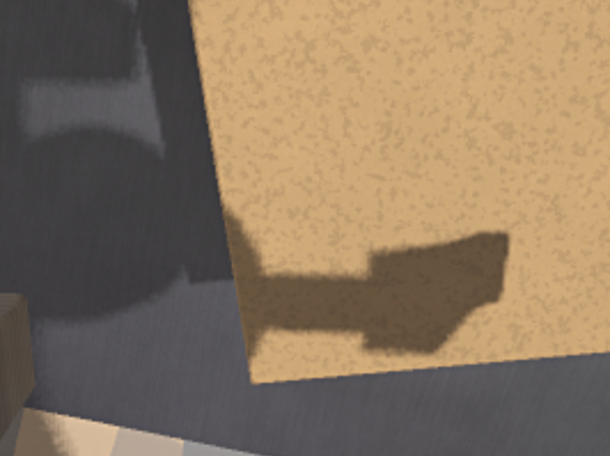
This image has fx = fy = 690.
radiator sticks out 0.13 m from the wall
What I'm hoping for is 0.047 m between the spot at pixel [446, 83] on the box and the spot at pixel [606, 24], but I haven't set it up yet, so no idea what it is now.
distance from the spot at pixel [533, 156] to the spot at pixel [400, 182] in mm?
31 mm

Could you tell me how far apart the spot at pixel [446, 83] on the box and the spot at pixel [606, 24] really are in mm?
36 mm

